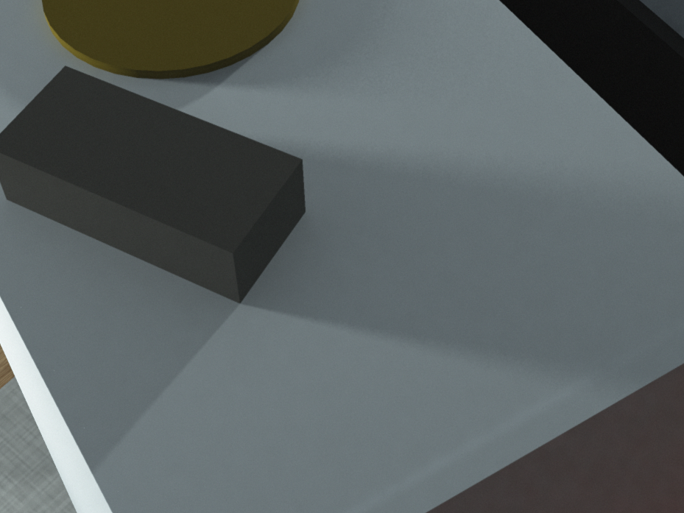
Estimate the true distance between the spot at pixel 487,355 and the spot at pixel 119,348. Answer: ~4.3 inches.
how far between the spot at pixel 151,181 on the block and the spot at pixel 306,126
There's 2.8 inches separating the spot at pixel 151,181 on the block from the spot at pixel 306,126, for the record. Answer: 2.8 inches.
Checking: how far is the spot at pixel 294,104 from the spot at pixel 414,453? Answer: ~5.6 inches.
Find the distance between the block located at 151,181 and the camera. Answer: ~14.2 inches.
